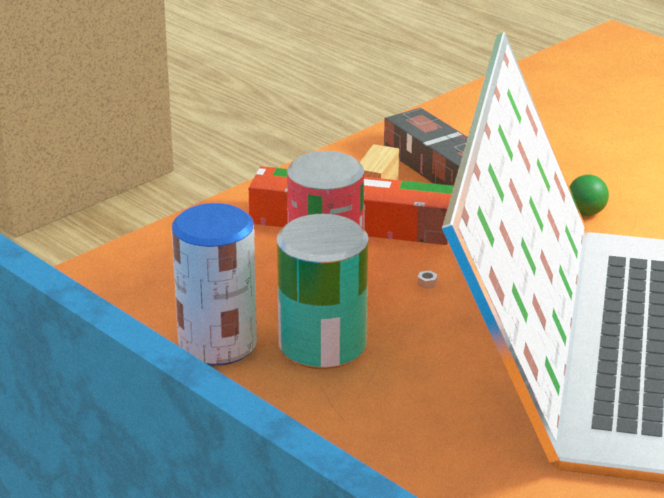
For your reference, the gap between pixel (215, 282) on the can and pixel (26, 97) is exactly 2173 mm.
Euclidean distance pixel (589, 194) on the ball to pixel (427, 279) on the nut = 268 mm.
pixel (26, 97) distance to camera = 3764 mm.
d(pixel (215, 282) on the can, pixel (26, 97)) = 2173 mm.
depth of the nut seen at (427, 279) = 1908 mm.
